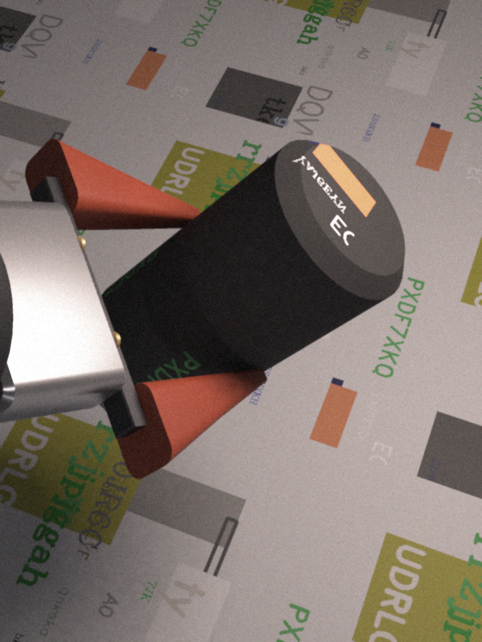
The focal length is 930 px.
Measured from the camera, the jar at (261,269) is 30.2 cm away.
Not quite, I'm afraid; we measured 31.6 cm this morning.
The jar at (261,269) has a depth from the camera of 31.6 cm.
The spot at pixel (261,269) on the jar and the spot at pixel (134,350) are 7.1 cm apart.
